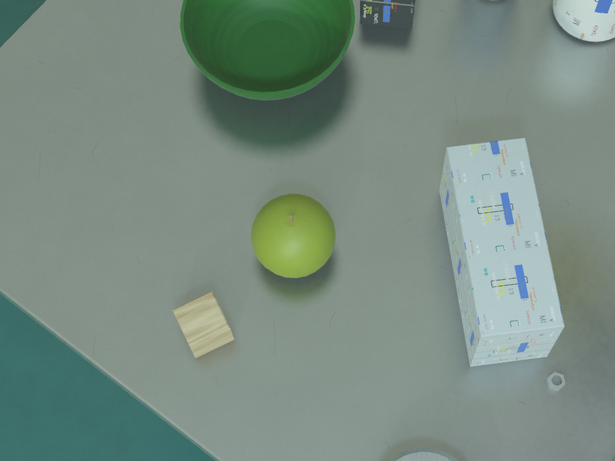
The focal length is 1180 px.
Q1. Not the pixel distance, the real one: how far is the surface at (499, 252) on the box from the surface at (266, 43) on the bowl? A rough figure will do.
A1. 0.32 m

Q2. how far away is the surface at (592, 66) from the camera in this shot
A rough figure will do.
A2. 1.07 m

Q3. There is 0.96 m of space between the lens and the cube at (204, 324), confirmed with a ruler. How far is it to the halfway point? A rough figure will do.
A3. 0.48 m

